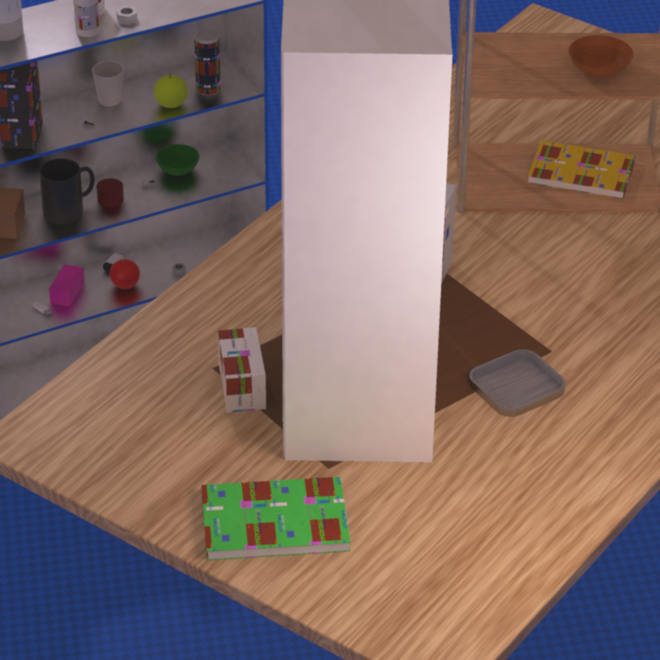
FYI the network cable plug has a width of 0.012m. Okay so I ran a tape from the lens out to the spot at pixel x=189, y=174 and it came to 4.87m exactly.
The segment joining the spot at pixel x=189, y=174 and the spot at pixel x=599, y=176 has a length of 1.1m.
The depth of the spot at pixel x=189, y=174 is 4.87m.
